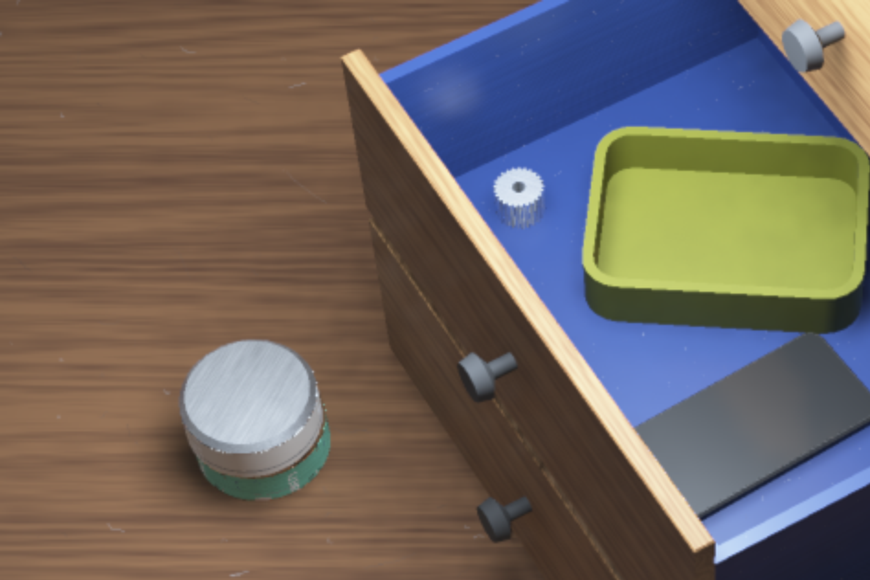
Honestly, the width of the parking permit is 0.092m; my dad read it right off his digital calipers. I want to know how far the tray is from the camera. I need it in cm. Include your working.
Physical size ≈ 16.0 cm
Edge pixels: (586, 222), (864, 237)
Size in the image = sqrt((864 - 586)^2 + (237 - 222)^2) = 278 px
Focal length ≈ 2640 px
Distance = focal length * physical size / size in the image = 2640 * 16.0 / 278 = 151.9 cm
